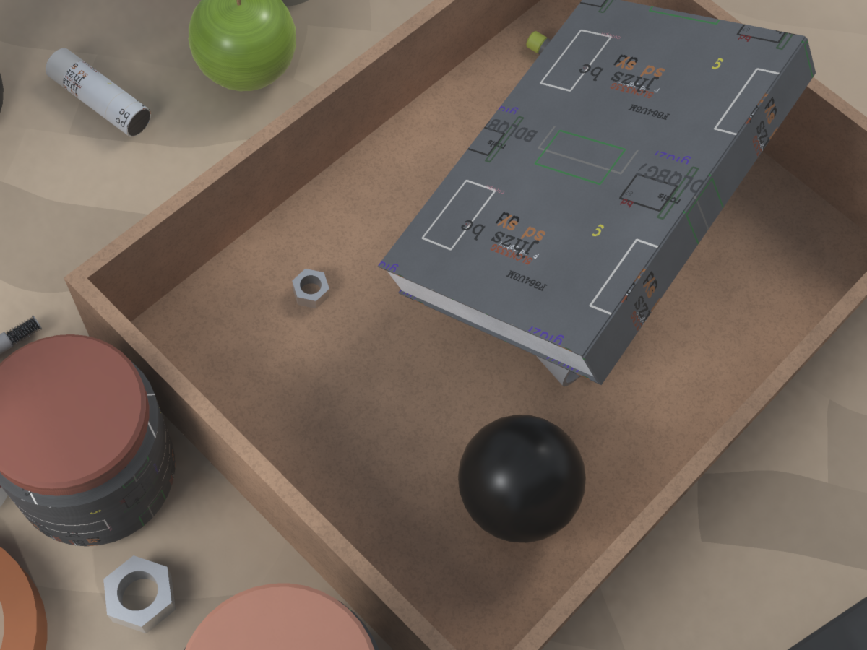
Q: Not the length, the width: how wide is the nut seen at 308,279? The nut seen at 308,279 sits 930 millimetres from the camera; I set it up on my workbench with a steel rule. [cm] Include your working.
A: Distance from the camera ≈ 93.0 cm (as stated)
Endpoints: (295, 293), (327, 283)
Size in pixels = √((327 − 295)² + (293 − 283)²) = 34 px
Focal length ≈ 1190 px
True size = distance from the camera × size in pixels / focal length = 93.0 × 34 / 1190 = 2.7 cm
